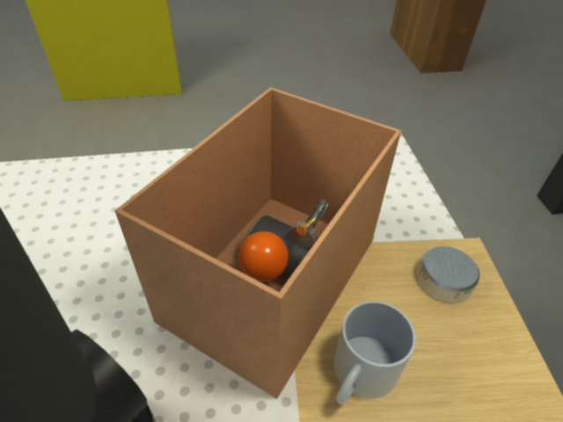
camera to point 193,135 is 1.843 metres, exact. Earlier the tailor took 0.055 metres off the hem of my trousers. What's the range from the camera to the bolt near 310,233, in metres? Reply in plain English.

Depth: 0.517 metres.

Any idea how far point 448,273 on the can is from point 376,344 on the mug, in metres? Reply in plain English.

0.137 metres

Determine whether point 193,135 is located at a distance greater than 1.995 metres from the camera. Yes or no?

no

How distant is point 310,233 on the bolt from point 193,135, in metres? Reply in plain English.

It comes to 1.431 metres.

